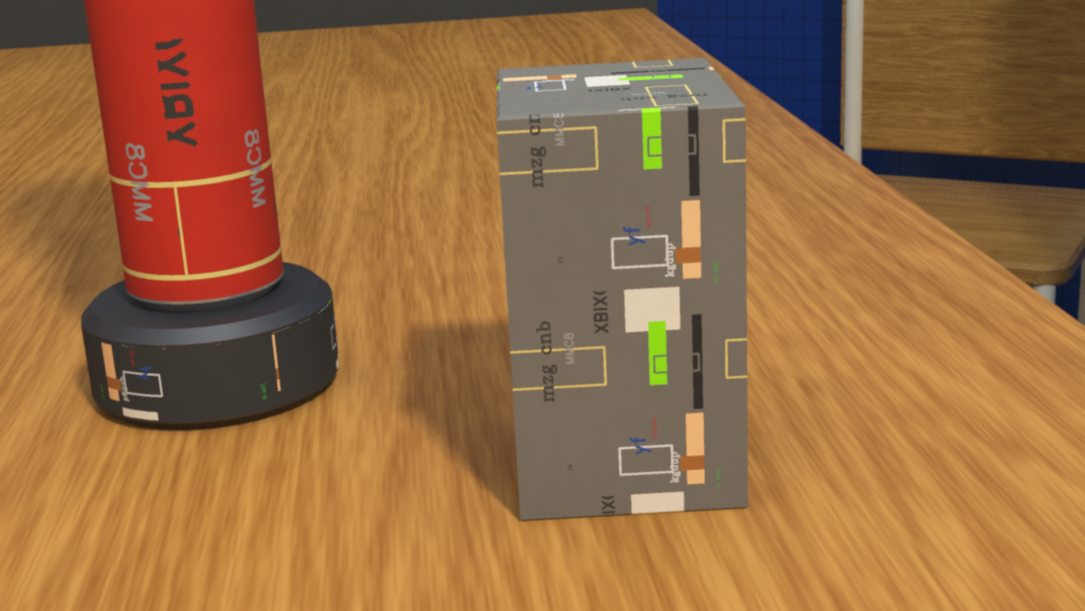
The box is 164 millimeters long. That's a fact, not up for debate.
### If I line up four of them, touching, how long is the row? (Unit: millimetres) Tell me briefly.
Going by the figure you gave, it's 656 millimeters.

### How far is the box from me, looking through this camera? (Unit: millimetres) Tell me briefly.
It's 493 millimeters away.

